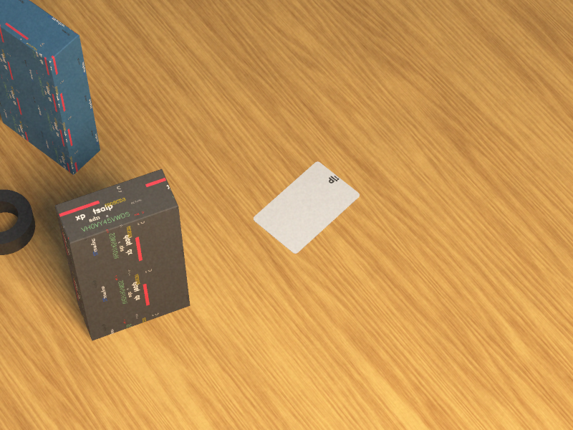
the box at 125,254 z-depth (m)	1.34
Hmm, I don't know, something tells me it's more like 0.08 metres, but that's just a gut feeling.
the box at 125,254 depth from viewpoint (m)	1.34
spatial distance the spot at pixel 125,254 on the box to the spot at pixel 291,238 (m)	0.2
